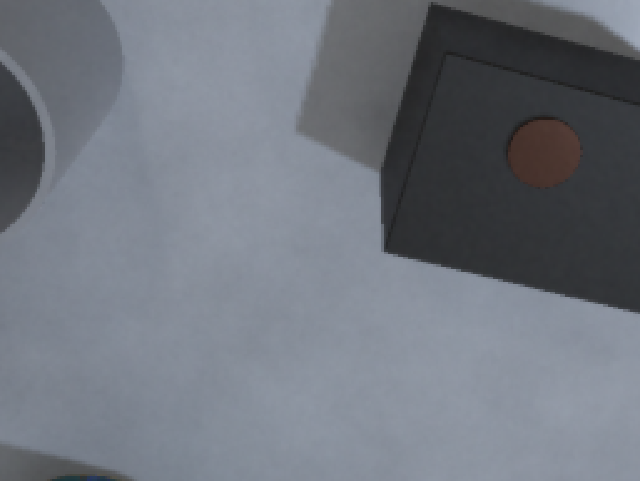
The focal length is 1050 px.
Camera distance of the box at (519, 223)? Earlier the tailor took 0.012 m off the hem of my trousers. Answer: About 0.348 m.
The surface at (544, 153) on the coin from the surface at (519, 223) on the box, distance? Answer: About 0.026 m.
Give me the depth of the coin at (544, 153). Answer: About 0.335 m.
